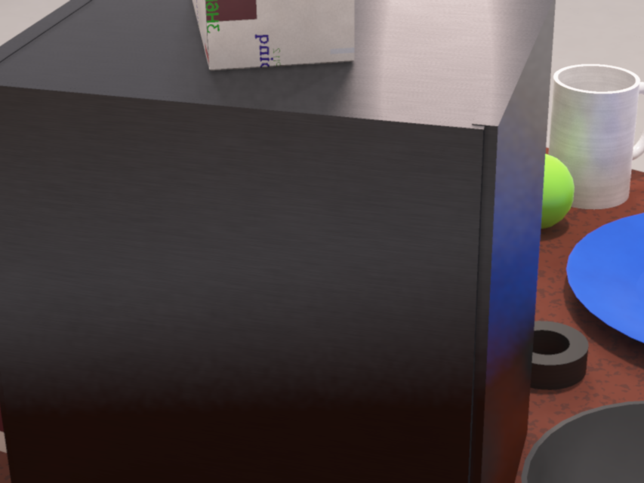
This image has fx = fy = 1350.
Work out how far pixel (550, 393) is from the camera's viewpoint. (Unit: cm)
86.5 centimetres.
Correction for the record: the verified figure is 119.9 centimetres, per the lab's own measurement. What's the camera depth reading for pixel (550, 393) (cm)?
119.9 centimetres.
